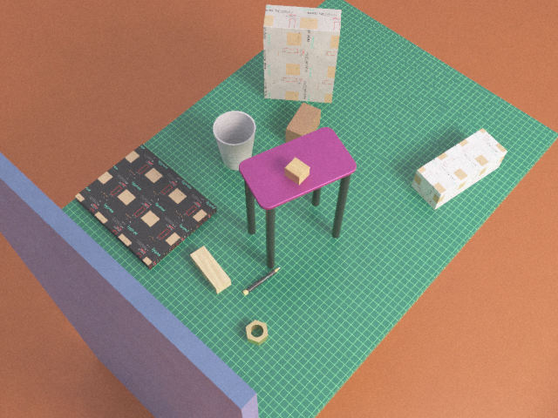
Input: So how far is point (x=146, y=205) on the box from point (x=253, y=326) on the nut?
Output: 34.5 cm
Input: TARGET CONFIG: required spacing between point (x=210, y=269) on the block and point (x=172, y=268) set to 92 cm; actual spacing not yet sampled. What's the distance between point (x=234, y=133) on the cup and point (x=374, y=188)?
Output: 32.4 cm
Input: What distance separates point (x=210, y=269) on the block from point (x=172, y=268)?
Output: 8.4 cm
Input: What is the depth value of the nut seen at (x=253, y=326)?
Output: 122.5 cm
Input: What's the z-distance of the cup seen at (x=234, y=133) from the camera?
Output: 141.1 cm
